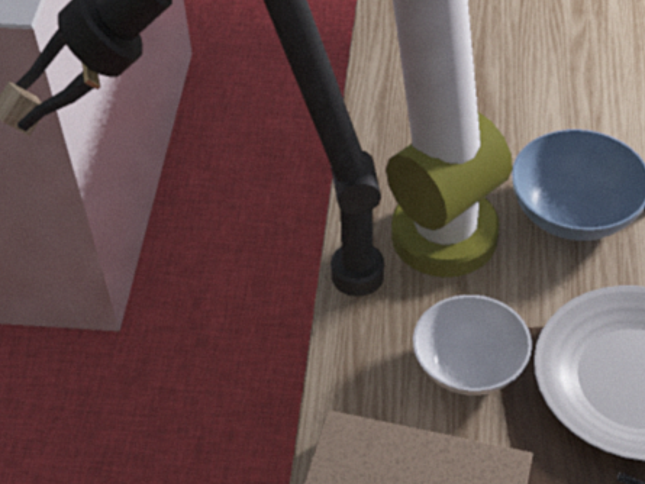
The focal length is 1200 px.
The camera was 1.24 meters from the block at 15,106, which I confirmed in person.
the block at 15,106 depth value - 1.24 meters
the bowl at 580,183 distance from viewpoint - 1.63 meters
